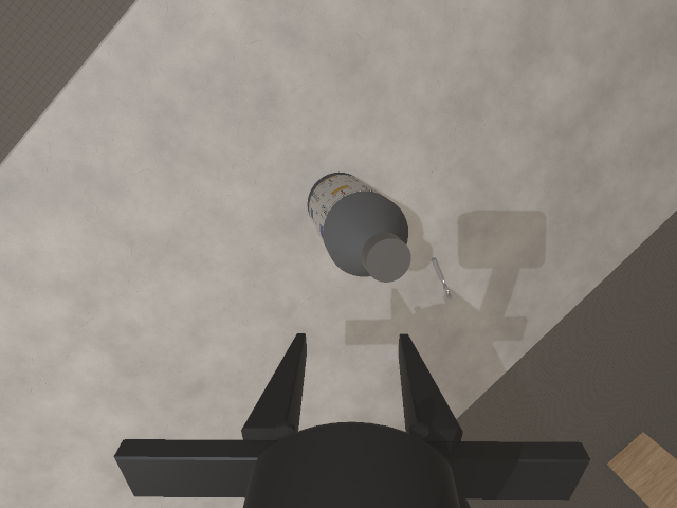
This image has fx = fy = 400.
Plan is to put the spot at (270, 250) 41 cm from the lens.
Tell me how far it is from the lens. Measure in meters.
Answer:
0.408 m
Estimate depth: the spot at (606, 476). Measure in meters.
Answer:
1.908 m
